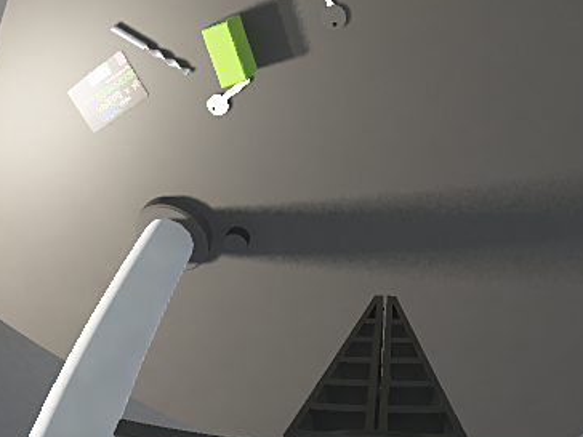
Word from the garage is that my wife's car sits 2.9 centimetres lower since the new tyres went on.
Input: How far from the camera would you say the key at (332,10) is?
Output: 41 centimetres
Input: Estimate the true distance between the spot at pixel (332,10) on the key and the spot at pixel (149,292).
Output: 29.9 centimetres
